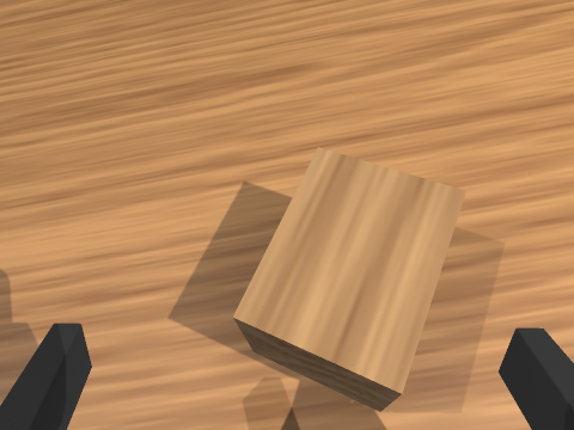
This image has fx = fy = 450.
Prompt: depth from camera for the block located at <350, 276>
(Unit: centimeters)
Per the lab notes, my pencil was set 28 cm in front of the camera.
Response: 13.7

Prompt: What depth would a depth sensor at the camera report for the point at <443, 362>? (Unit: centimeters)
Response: 17.1

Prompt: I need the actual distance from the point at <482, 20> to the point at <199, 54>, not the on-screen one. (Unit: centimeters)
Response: 15.9

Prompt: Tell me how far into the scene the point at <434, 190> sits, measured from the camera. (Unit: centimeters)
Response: 15

